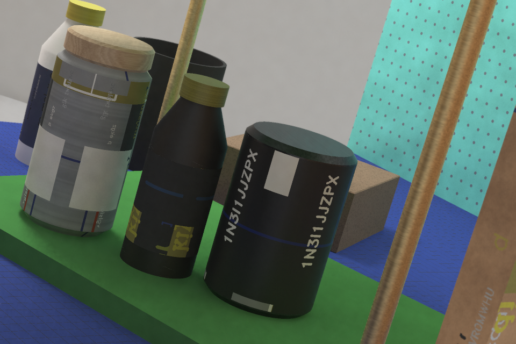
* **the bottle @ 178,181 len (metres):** 0.132
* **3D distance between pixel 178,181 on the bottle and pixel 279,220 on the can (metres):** 0.071
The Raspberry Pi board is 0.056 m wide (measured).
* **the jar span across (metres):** 0.064
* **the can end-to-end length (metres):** 0.125
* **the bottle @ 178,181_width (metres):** 0.049
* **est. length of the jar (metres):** 0.139
